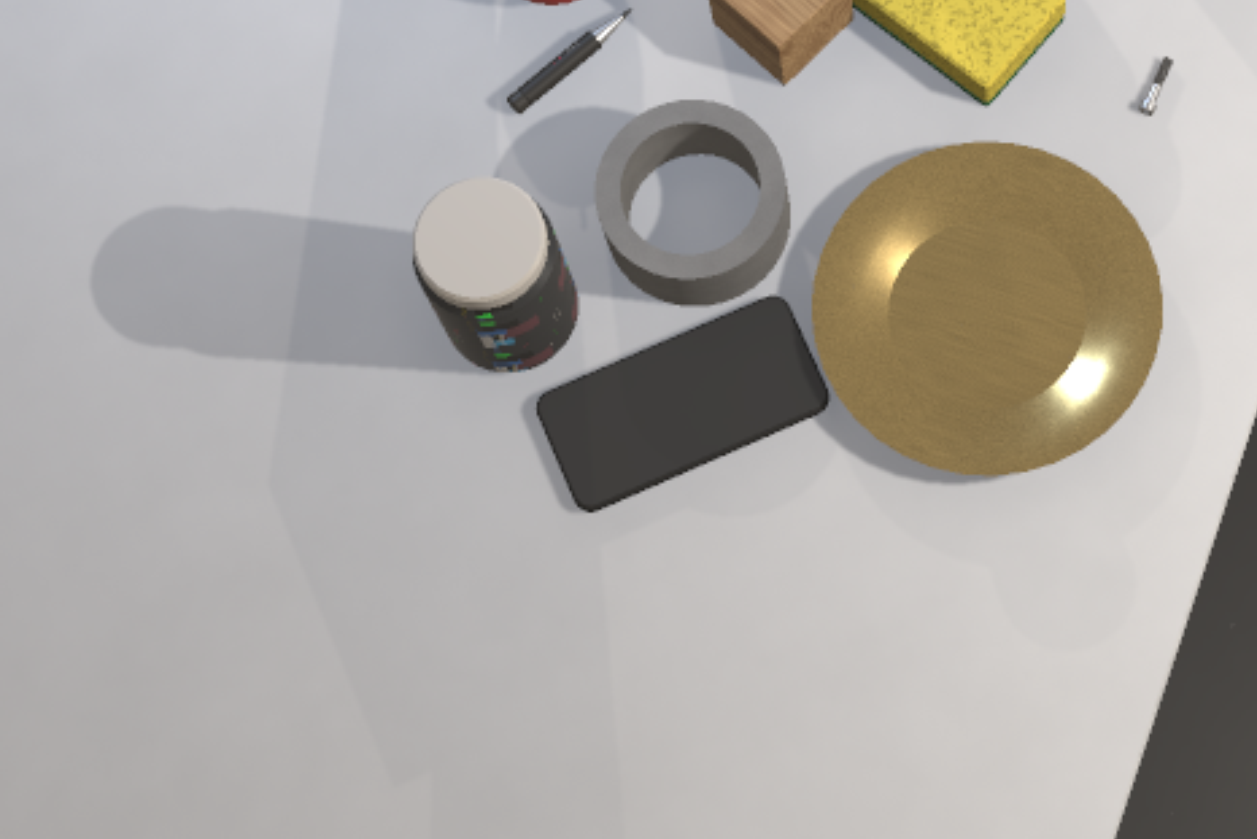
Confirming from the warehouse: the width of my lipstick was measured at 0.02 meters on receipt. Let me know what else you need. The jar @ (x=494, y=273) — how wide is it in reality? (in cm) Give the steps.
Depth ≈ 156.9 cm
Edge pixels: (431, 306), (557, 243)
Apparent span = √((557 - 431)² + (306 - 243)²) = 141 px
Focal length ≈ 3060 px
Physical span = depth × apparent span / focal length = 156.9 × 141 / 3060 = 7.2 cm
